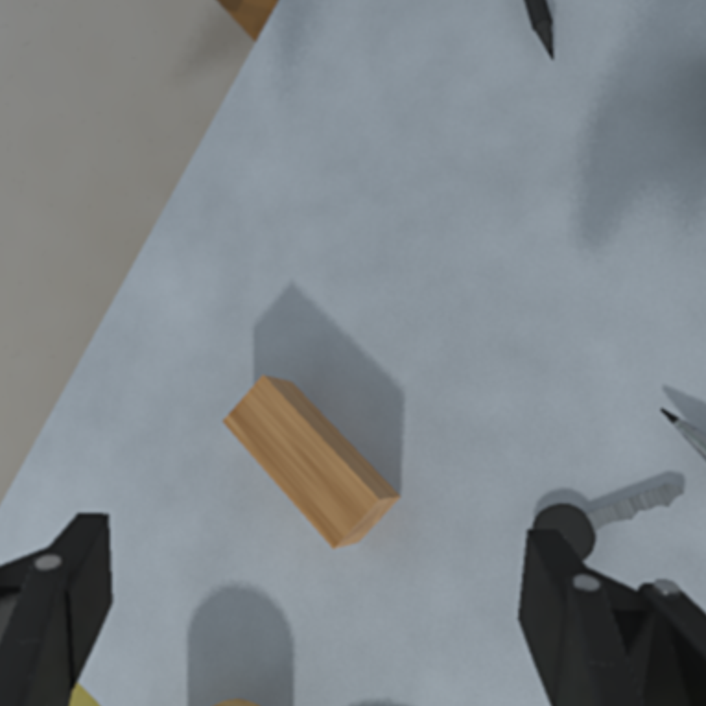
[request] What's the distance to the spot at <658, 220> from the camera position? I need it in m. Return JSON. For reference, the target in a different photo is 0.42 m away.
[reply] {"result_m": 0.253}
